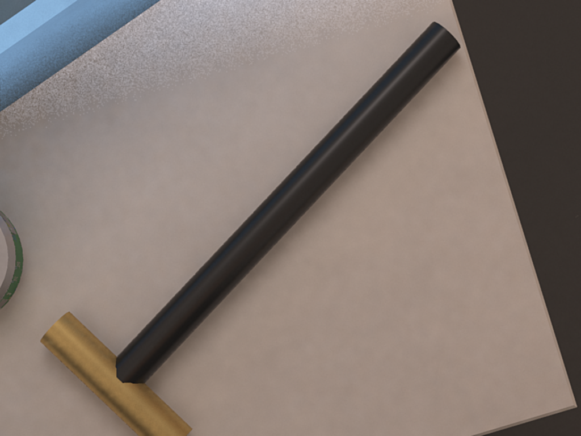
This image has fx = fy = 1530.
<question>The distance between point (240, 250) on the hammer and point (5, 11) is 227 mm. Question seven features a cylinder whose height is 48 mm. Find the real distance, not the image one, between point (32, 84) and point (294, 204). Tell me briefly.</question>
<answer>As the crow flies, point (32, 84) to point (294, 204) is 191 mm.</answer>
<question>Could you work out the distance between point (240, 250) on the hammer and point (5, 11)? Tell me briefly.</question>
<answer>As the crow flies, point (240, 250) on the hammer to point (5, 11) is 227 mm.</answer>
